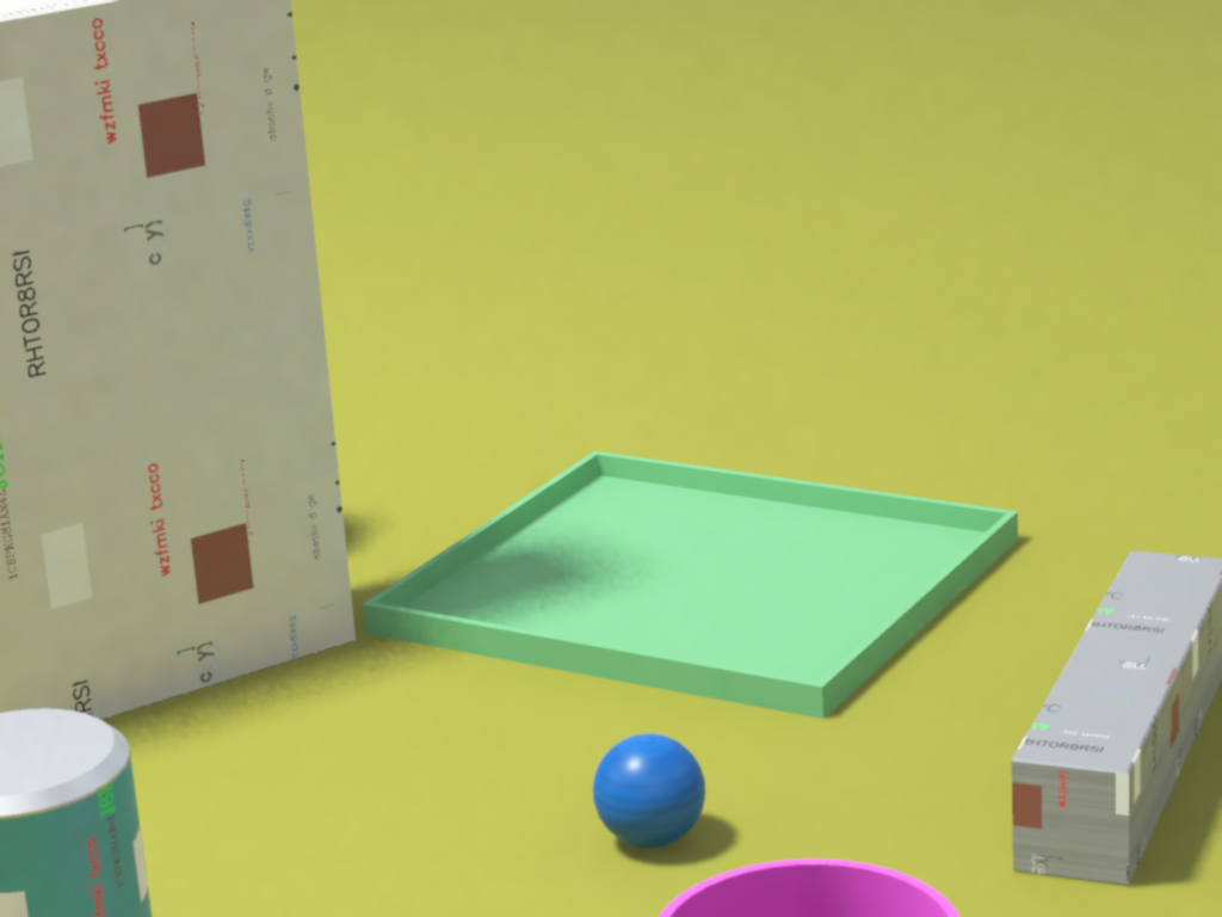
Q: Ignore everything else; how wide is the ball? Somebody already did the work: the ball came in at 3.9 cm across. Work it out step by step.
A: Physical size = 3.9 cm (as stated)
So the width is 3.9 cm.
